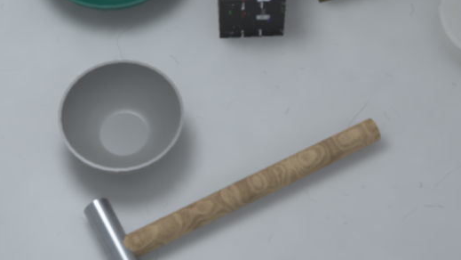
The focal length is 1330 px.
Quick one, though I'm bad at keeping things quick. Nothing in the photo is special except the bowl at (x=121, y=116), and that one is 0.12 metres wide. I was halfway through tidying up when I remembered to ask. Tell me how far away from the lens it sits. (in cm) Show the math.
True span ~ 12.0 cm, as given
Edges: (78, 159), (164, 73)
Apparent span = sqrt((164 - 78)**2 + (159 - 73)**2) = 122 px
Depth = focal length * true span / apparent span = 1330 * 12.0 / 122 = 130.8 cm
